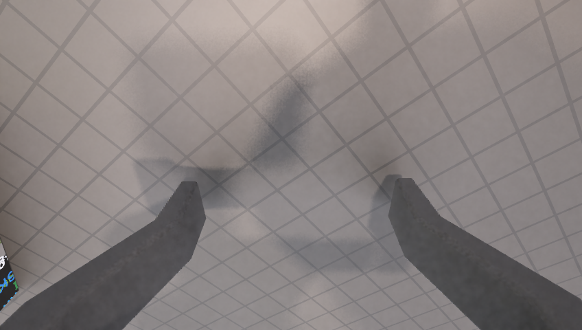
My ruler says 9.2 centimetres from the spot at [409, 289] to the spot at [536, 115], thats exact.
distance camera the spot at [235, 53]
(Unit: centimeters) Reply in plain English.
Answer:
Depth: 8.4 centimetres.
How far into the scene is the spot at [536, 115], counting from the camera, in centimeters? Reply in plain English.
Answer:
It's 9.3 centimetres away.
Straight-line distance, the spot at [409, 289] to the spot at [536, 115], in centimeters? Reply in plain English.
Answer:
I'll go with the given 9.2 centimetres.
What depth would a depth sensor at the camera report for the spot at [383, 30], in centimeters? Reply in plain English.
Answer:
The camera is 8 centimetres from the spot at [383, 30].
